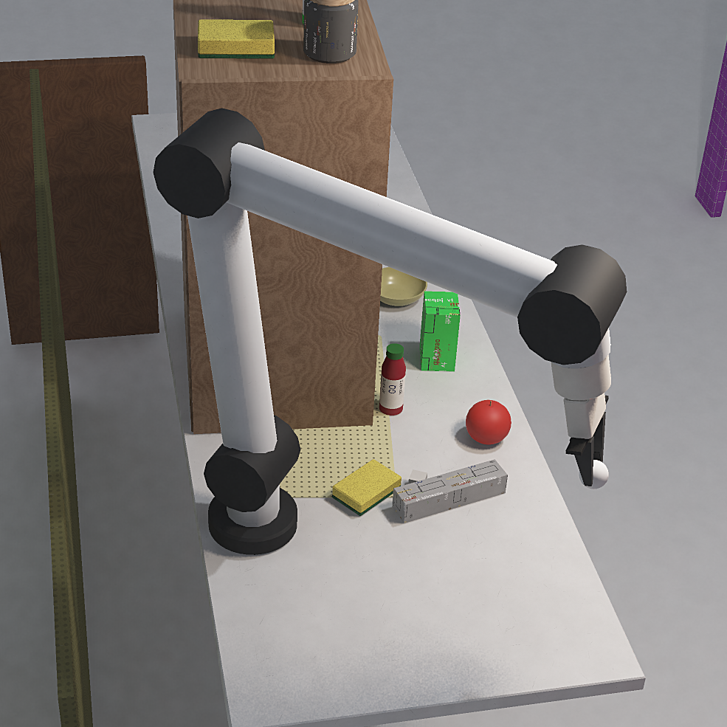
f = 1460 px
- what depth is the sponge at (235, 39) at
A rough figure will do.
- around 7 ft
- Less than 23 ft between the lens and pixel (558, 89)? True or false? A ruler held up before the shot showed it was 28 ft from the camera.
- false
